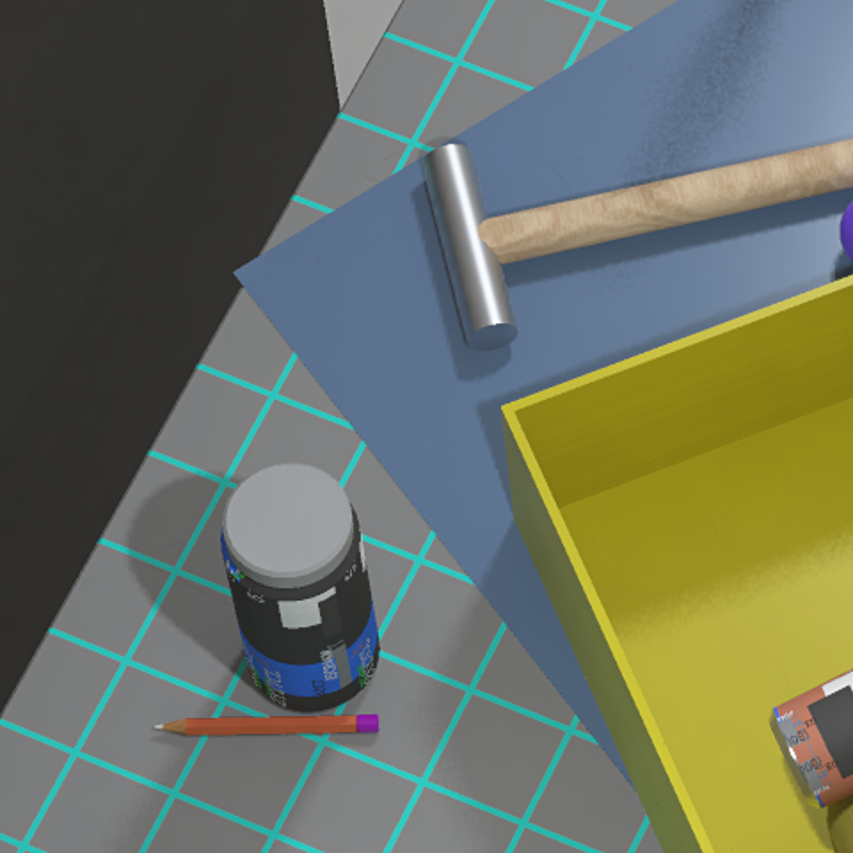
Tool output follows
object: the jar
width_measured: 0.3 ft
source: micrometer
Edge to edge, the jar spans 0.3 ft.
